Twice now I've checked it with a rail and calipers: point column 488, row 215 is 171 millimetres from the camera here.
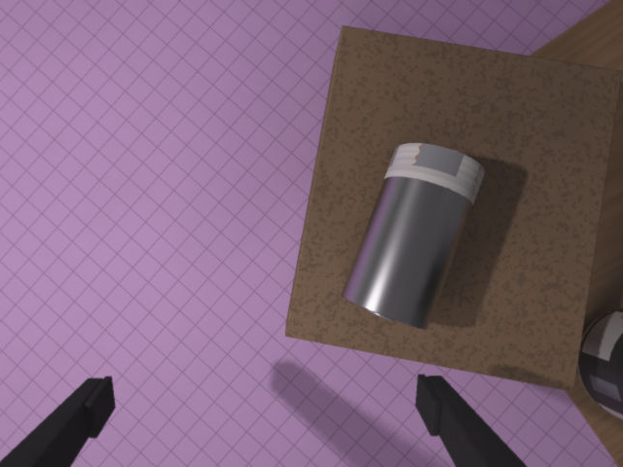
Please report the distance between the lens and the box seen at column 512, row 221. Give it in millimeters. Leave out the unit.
171
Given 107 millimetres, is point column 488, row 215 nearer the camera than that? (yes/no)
No
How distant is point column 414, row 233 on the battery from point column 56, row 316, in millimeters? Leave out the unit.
181
